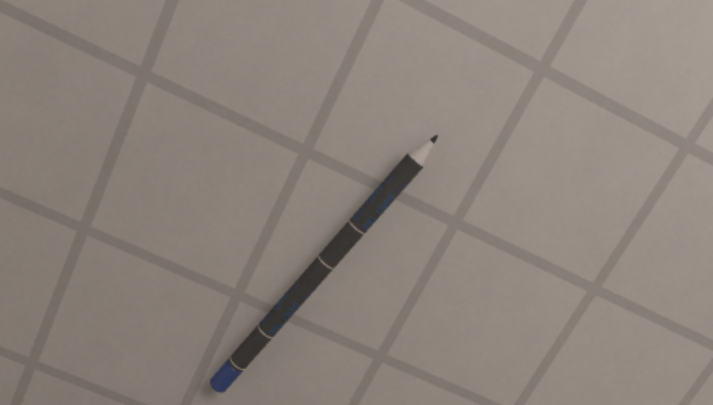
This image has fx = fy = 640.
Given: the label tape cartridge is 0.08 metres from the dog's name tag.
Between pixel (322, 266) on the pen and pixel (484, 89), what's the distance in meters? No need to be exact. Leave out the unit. 0.08
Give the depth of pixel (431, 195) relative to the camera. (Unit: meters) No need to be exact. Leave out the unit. 0.22
